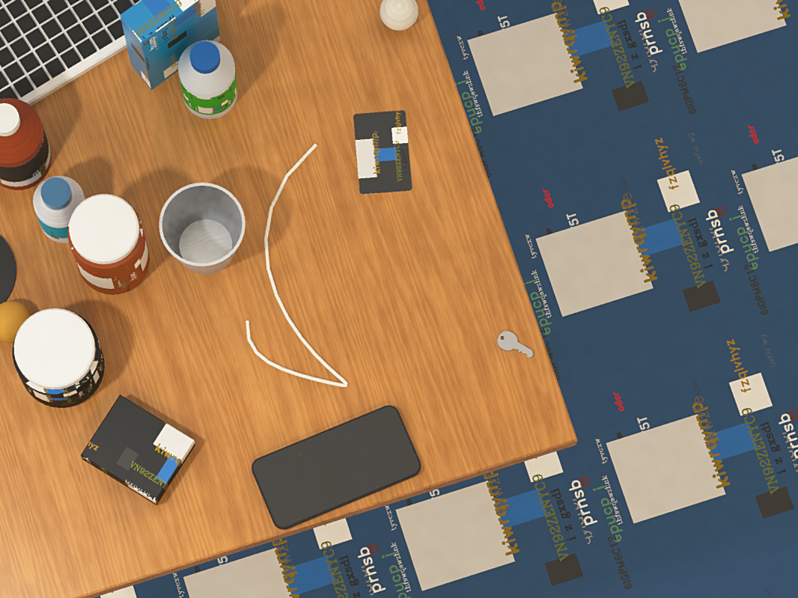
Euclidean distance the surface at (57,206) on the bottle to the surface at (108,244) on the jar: 8cm.
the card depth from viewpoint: 327cm.
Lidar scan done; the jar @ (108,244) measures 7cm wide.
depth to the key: 314cm.
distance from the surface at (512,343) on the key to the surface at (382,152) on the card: 23cm.
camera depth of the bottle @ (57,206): 307cm.
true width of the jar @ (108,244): 7cm.
